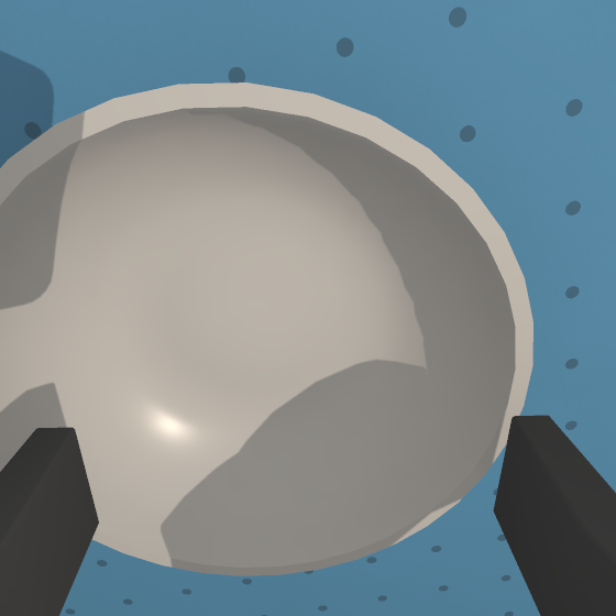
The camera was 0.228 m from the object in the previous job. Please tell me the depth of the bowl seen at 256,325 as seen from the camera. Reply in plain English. The depth is 0.116 m.
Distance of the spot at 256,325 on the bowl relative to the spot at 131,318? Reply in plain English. That's roughly 0.028 m.
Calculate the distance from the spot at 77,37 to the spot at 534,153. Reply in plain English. My estimate is 0.09 m.
